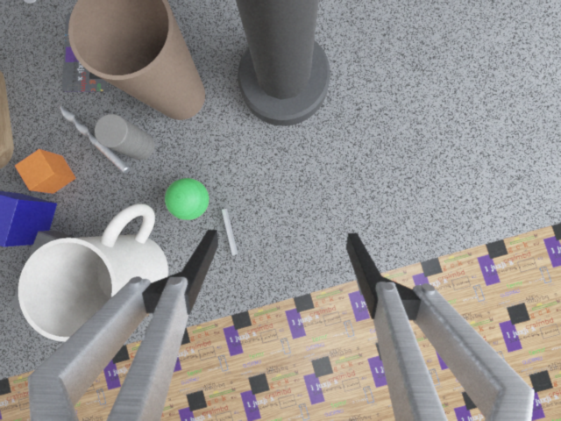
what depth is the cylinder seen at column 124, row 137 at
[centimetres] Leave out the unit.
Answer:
25.1
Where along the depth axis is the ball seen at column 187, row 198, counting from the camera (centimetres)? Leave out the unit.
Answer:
25.7
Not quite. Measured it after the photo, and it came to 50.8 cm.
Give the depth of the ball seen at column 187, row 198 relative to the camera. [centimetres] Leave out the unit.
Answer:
50.8
